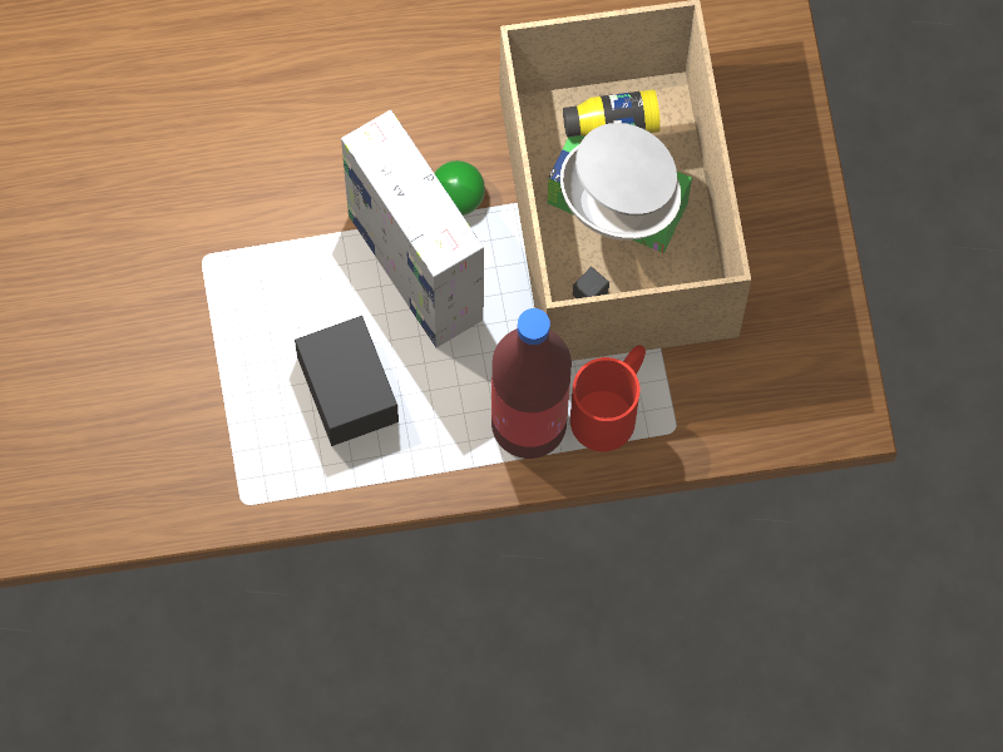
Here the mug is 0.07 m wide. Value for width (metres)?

0.07 m.

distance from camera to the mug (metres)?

3.72 m.

